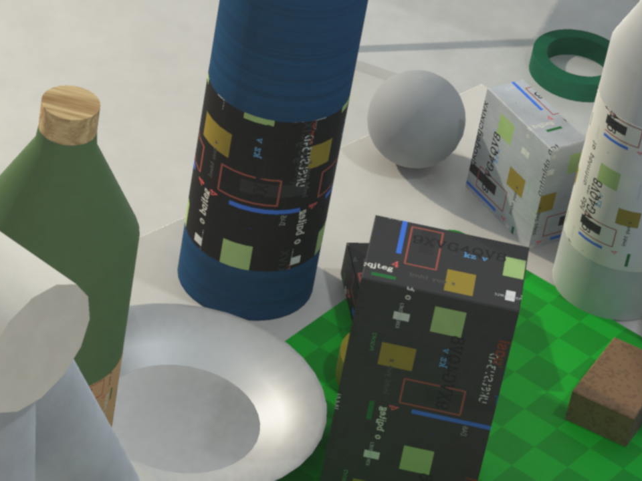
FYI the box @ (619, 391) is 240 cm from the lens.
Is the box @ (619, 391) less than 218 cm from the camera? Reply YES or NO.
NO
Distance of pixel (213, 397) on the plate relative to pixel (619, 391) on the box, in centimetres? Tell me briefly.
It comes to 32 cm.
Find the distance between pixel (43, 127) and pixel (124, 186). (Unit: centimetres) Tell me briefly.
I get 201 cm.
